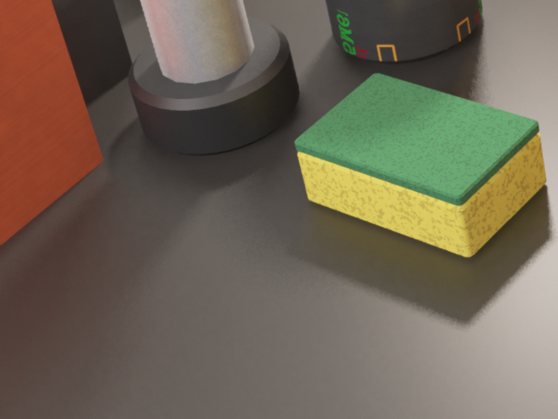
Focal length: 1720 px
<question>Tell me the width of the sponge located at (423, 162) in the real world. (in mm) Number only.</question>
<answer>72</answer>
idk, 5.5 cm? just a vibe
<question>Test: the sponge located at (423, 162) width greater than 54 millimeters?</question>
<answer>yes</answer>
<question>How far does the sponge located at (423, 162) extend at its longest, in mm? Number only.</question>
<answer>107</answer>
